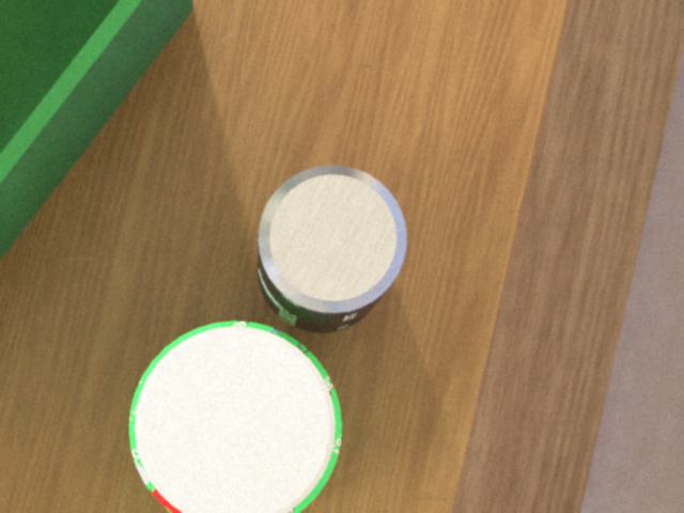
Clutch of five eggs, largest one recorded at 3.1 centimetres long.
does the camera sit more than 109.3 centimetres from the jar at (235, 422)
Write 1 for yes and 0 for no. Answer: 0
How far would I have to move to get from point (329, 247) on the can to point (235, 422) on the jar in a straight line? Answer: 7 centimetres
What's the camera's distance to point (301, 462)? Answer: 80.2 centimetres
